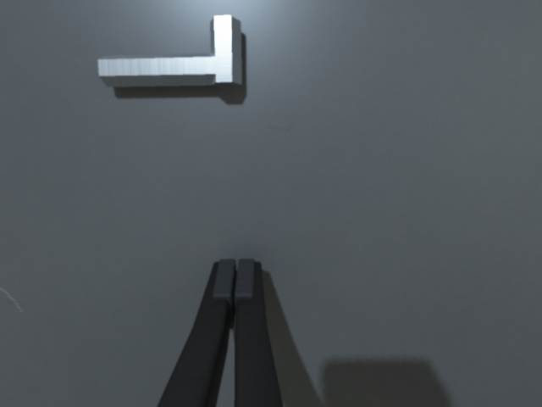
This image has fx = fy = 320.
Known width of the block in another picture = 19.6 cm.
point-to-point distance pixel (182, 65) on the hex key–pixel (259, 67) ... 2.4 cm
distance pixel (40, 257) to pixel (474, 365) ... 16.3 cm
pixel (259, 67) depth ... 10.6 cm
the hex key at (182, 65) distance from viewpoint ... 10 cm
